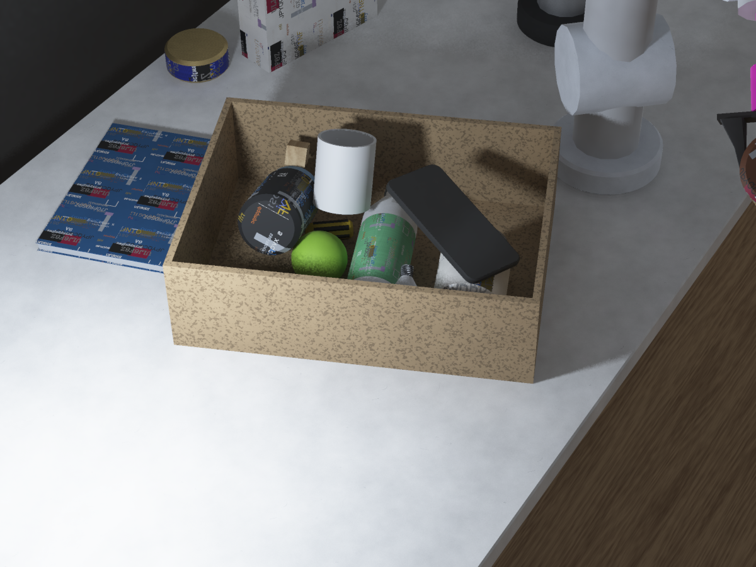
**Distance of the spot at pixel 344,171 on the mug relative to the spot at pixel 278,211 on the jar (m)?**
0.09 meters.

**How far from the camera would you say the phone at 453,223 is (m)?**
1.75 meters.

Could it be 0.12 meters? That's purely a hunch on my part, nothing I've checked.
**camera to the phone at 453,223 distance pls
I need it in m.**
1.75 meters.

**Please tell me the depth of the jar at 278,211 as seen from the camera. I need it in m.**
1.77 meters.

